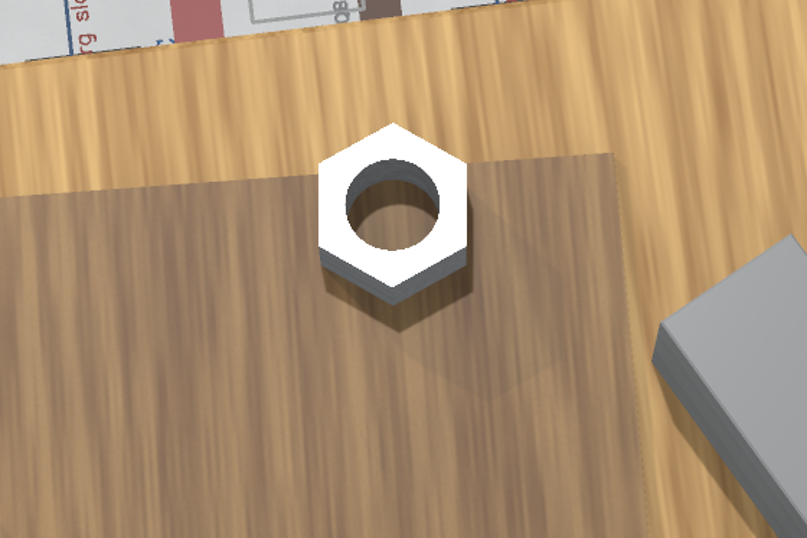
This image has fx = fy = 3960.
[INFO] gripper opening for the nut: 3.2 cm
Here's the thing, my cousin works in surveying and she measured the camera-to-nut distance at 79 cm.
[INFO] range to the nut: 79 cm
